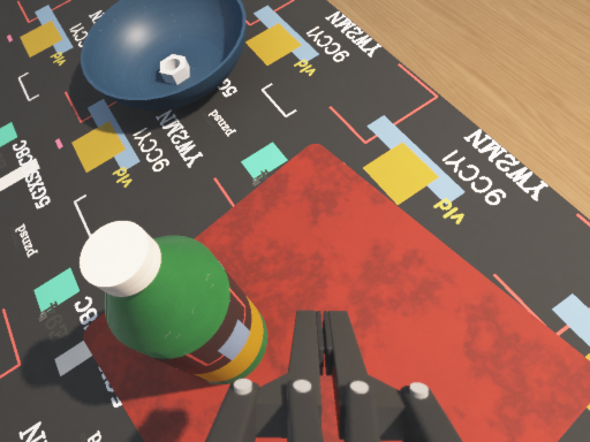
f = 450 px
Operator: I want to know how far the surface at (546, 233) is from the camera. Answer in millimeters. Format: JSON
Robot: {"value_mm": 327}
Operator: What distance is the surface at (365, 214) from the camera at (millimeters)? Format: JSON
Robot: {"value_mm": 356}
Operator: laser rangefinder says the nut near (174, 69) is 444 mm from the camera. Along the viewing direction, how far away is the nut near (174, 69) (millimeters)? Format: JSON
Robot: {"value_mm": 444}
